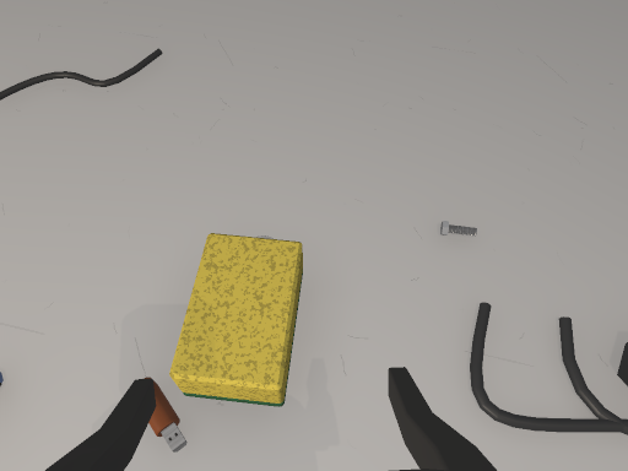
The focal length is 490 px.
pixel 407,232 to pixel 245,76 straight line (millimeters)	205
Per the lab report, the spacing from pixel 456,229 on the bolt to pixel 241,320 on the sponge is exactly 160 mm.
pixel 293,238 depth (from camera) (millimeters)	335
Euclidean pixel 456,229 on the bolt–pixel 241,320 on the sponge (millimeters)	160
